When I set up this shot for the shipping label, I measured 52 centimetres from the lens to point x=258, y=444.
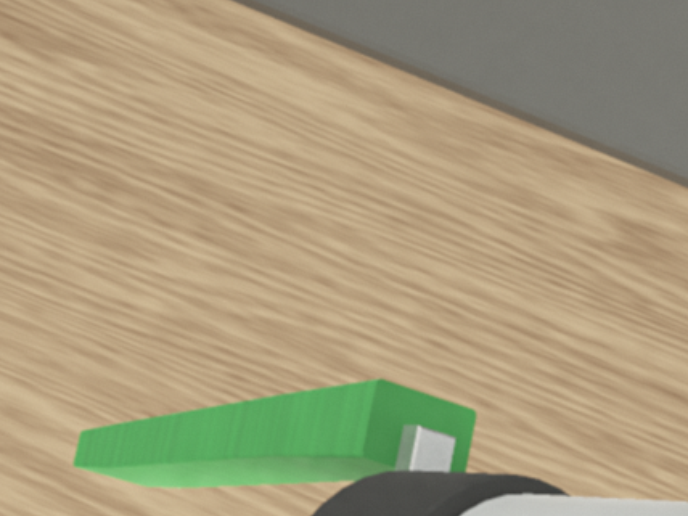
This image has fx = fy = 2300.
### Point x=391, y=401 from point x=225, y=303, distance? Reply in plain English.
I get 110.6 centimetres.

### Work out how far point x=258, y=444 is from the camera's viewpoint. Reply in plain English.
52 centimetres, as you mentioned.

